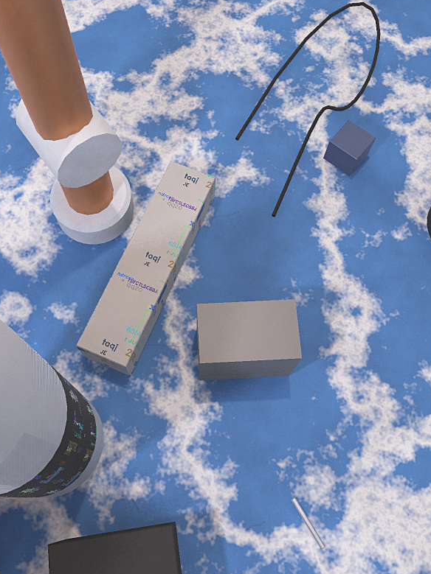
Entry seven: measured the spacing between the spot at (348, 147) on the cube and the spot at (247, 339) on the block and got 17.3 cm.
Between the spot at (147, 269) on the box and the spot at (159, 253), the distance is 1.4 cm.
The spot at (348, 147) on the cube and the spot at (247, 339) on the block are 17.3 cm apart.
